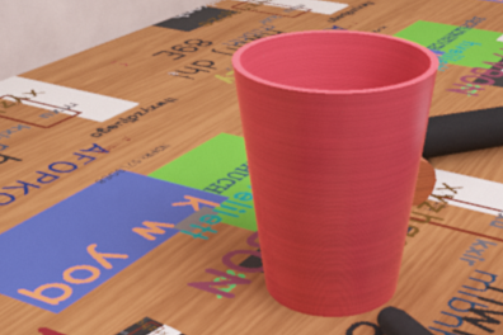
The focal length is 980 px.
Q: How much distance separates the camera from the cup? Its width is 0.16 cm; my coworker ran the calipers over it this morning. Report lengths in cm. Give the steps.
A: 0.16 cm can't be right, so I'll go by the picture.
Physical span ≈ 7.0 cm
Edges: (249, 173), (417, 173)
Span in the image = 417 − 249 = 168 px
Distance = focal length × physical span / span in the image = 980 × 7.0 / 168 = 40.8 cm
